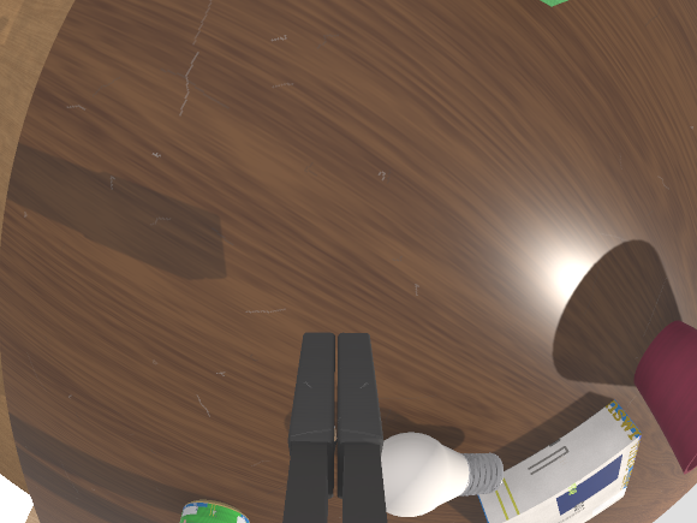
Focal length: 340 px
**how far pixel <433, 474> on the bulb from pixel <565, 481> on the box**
127 mm

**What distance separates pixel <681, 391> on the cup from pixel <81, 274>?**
338 mm

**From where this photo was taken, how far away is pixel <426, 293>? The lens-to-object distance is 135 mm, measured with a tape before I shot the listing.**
135 mm

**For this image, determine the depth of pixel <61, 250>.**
113 mm

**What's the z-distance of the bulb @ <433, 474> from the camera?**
132 mm

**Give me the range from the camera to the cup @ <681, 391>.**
127 mm

